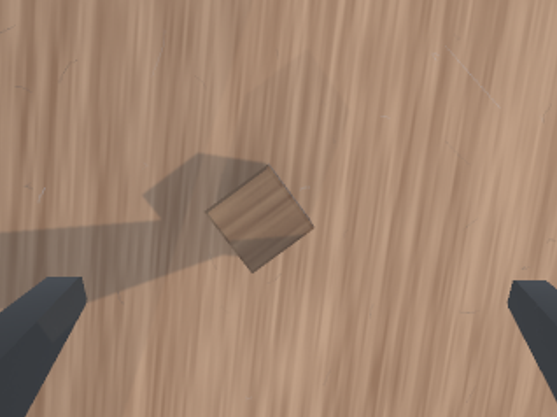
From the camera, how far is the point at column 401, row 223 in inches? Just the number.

6.5

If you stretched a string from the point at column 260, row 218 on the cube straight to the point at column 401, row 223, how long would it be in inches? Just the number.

2.1

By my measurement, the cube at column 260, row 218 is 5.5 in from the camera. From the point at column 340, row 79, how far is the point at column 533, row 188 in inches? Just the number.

3

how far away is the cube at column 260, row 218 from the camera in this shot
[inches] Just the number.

5.5

